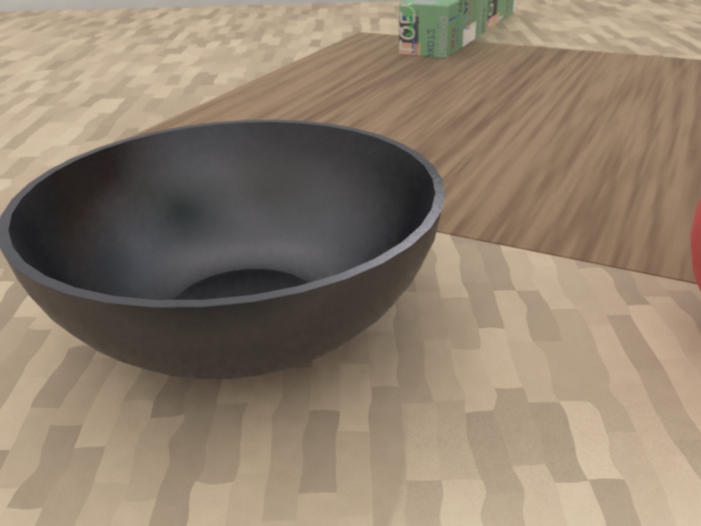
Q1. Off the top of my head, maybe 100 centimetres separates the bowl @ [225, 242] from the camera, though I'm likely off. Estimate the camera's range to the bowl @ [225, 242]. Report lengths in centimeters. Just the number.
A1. 27

